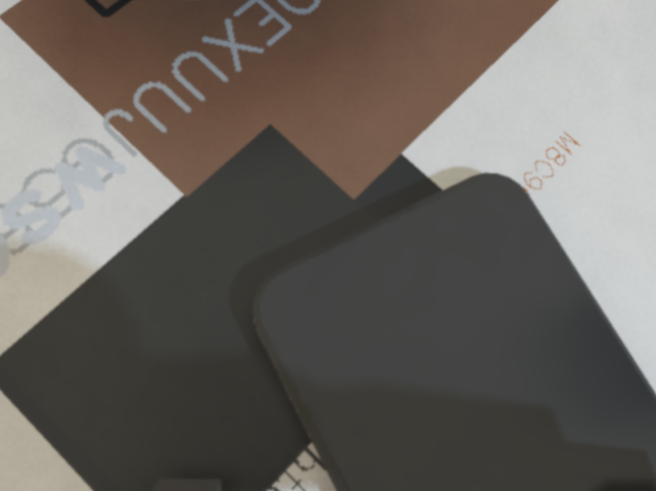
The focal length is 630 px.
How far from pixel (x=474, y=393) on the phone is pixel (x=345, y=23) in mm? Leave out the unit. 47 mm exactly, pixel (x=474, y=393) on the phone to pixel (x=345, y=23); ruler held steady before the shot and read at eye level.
47

